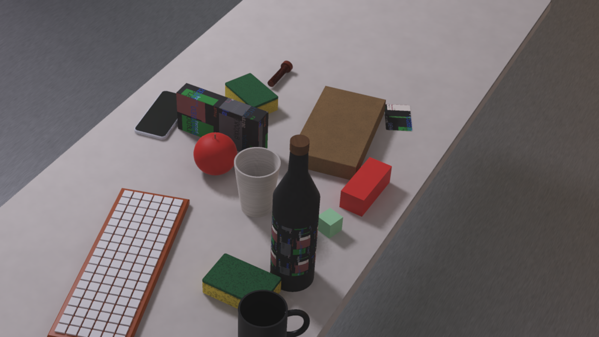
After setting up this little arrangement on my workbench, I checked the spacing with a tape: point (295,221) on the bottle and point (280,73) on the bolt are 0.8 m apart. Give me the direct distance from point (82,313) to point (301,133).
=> It comes to 0.7 m.
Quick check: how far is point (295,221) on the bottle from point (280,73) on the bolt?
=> 0.8 m, as you mentioned.
